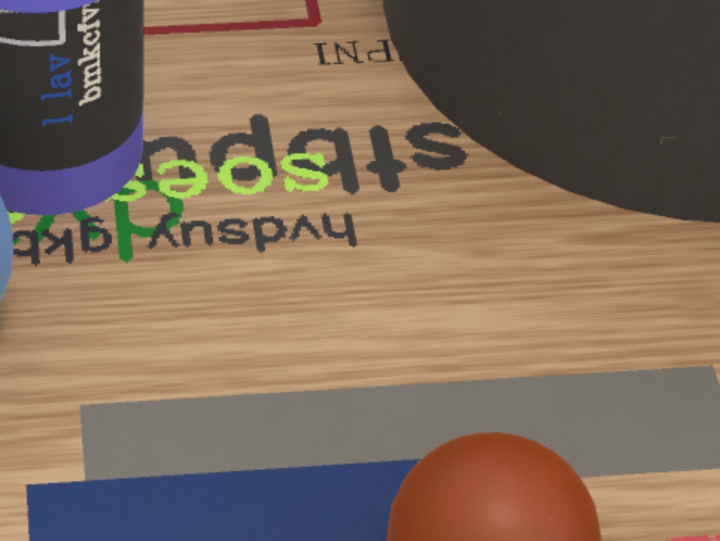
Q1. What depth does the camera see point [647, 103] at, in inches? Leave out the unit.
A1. 21.7

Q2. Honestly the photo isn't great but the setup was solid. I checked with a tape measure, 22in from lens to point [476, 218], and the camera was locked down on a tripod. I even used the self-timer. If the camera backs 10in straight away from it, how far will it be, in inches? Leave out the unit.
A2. 32

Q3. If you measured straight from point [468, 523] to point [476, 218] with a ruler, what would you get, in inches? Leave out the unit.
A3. 5

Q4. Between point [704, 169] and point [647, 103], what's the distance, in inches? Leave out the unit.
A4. 0.9

